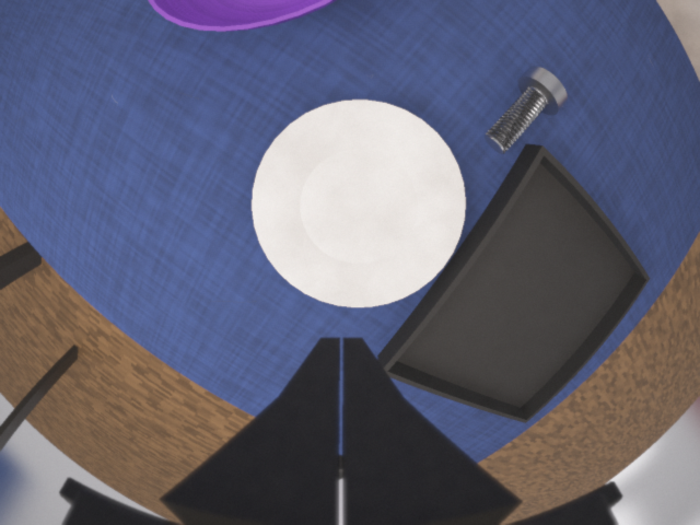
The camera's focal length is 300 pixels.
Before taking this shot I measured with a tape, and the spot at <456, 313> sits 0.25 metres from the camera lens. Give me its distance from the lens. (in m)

0.25 metres

